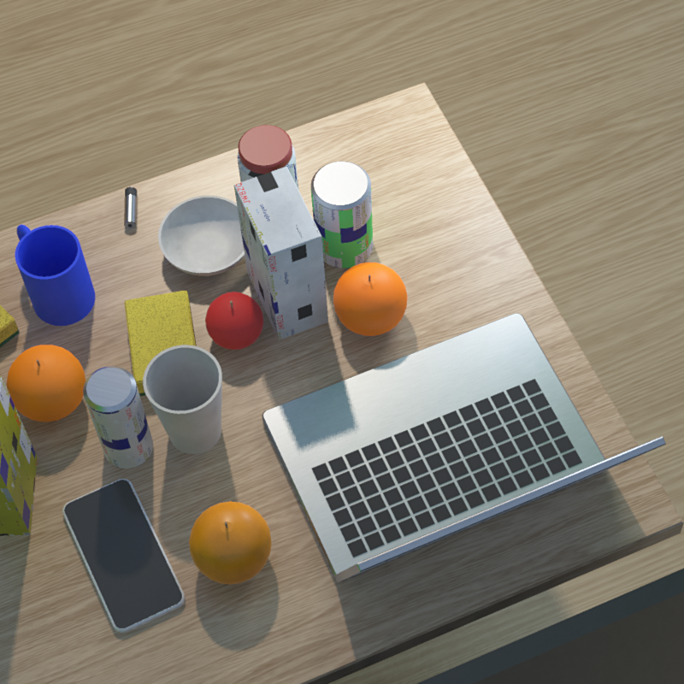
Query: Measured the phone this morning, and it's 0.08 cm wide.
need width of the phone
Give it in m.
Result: 0.08 cm can't be right. It looks like about 0.08 m.
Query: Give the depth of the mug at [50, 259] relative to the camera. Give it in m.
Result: 1.79 m
